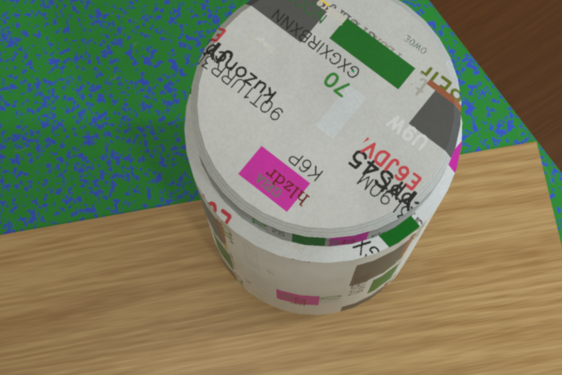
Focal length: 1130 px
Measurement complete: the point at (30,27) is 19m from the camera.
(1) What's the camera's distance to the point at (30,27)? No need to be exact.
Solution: About 0.43m, going by the photo. Is 19m a typo?
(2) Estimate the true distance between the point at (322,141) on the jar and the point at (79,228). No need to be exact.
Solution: Approx. 0.15m
